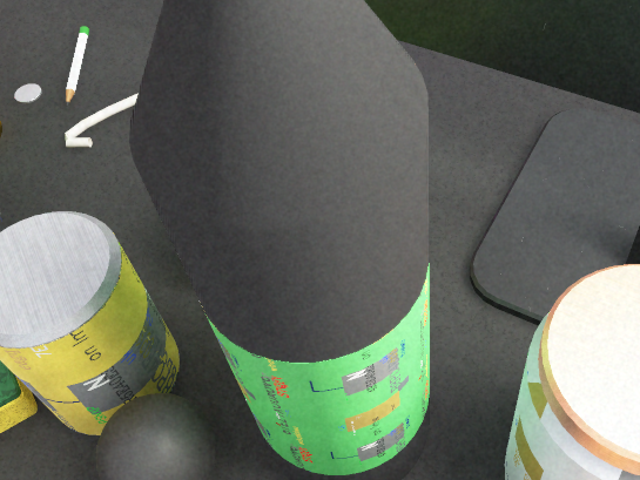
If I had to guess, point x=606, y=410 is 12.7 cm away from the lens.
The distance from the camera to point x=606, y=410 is 25.6 cm.
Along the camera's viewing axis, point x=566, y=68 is 38.1 cm out.
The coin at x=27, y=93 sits 59.2 cm from the camera.
